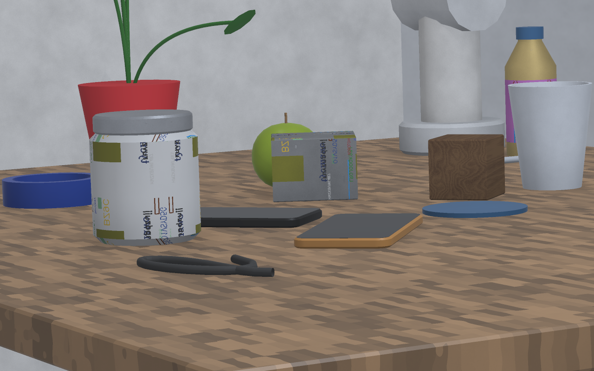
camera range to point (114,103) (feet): 8
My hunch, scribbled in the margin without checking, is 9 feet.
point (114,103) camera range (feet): 8
